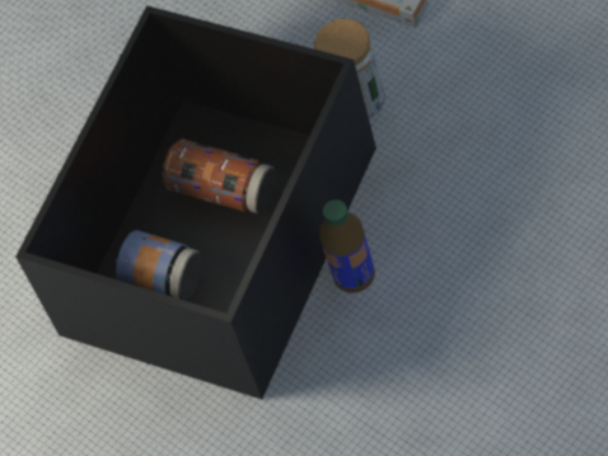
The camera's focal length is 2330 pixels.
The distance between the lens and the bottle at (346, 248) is 2.97 metres.
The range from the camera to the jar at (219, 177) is 3.11 metres.
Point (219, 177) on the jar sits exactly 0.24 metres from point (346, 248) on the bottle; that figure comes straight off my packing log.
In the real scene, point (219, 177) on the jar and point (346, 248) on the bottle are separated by 0.24 metres, point to point.
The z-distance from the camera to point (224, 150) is 3.23 metres.
